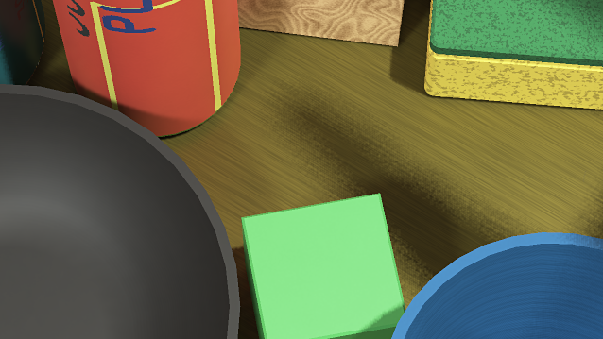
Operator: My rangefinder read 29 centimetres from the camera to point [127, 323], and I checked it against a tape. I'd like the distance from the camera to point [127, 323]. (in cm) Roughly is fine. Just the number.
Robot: 29
